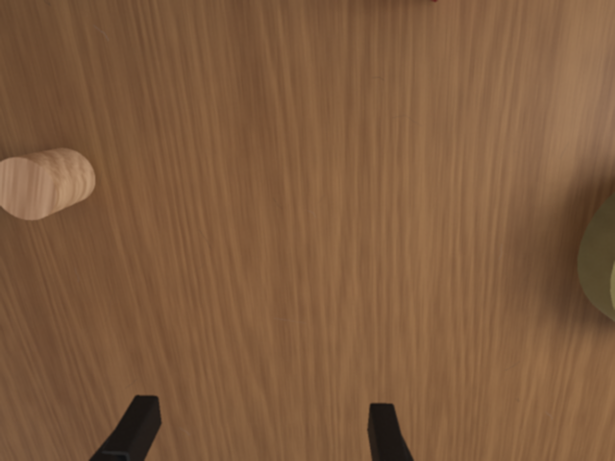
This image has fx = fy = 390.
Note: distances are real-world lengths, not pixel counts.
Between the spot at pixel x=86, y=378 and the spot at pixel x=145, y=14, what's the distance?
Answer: 20.4 cm
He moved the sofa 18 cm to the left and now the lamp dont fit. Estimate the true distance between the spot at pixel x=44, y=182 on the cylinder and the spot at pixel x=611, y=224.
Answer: 25.9 cm
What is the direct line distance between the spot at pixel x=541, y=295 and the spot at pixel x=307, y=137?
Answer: 15.4 cm
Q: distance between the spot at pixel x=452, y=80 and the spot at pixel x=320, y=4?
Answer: 6.8 cm
